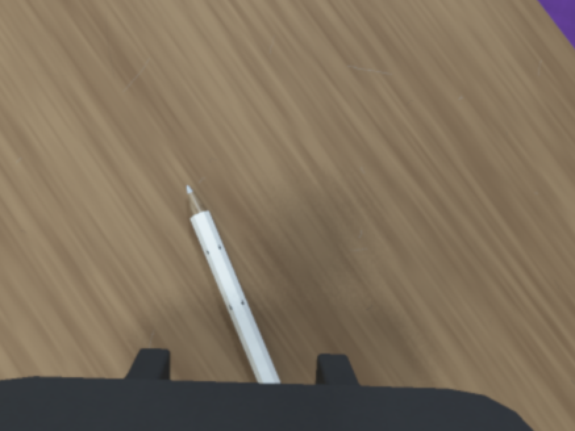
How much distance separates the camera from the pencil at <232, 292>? Around 211 mm
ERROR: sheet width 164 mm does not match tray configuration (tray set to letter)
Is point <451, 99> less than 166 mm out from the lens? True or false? False
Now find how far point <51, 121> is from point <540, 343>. Around 249 mm
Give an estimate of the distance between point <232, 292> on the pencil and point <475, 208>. Around 122 mm
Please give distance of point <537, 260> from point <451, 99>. Around 87 mm
